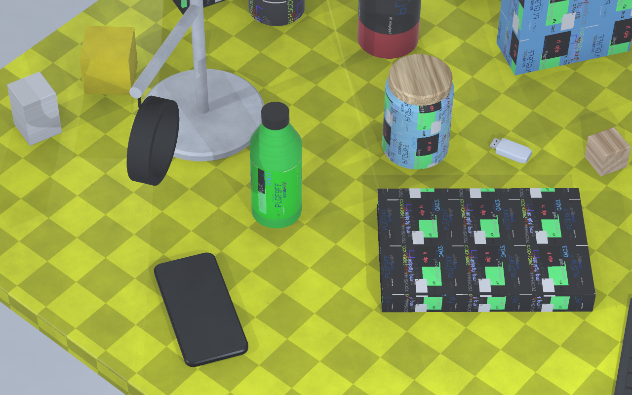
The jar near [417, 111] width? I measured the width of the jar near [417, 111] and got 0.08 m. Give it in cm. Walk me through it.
Real size: about 8.0 cm (as stated)
There's nothing to calculate: the width is 8.0 cm.
